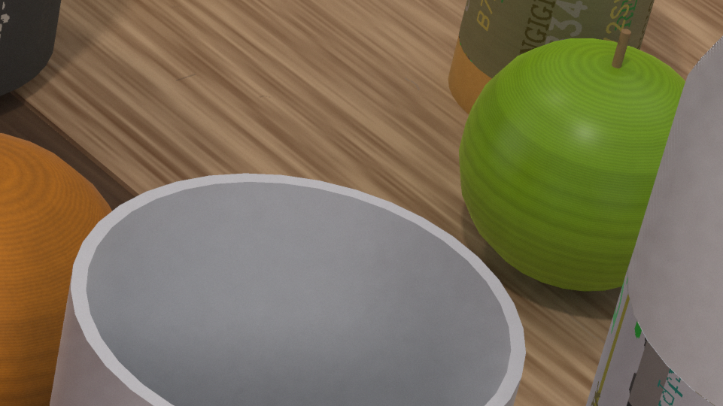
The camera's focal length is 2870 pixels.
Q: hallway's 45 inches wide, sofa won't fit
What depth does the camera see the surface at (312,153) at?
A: 30 inches.
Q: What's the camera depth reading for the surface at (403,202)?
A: 30 inches.
